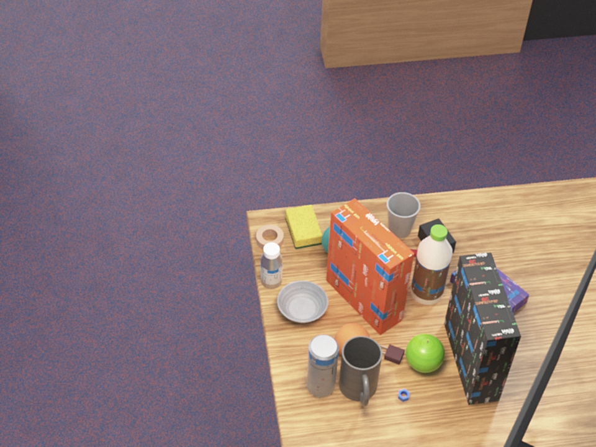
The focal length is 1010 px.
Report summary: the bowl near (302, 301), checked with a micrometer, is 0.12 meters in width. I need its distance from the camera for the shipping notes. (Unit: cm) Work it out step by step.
Real size = 12.0 cm (your figure)
Opposite edges: (277, 301), (328, 301)
Size in pixels = 328 - 277 = 51 px
Distance = focal length · real size / size in pixels = 1010 · 12.0 / 51 = 237.6 cm
